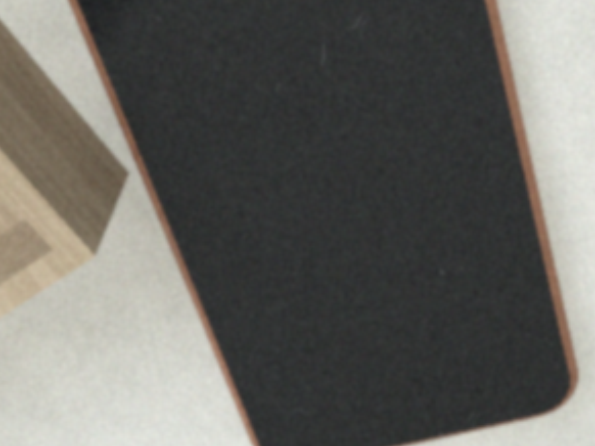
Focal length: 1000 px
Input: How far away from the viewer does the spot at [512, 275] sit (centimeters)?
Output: 20.4
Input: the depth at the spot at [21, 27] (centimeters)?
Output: 19.1
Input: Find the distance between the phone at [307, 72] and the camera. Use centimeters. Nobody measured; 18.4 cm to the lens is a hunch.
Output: 18.5
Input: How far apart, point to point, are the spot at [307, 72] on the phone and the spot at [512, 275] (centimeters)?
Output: 6
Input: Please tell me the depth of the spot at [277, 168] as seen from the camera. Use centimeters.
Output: 19.4
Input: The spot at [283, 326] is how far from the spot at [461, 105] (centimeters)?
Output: 6
